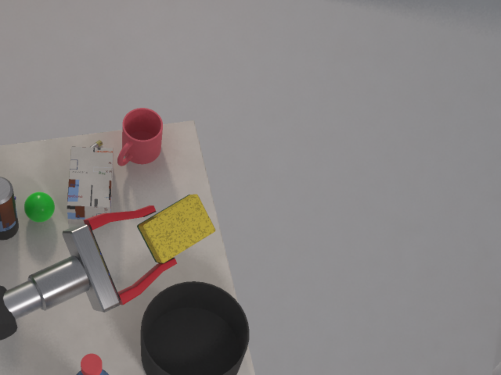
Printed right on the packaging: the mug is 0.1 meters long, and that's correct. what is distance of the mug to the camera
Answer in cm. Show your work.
Real size ≈ 10.0 cm, as given
Opposite edges: (138, 163), (143, 108)
Size in the image = √((143 - 138)² + (163 - 108)²) = 55 px
Focal length ≈ 1060 px
Depth = focal length × real size / size in the image = 1060 × 10.0 / 55 = 192.7 cm
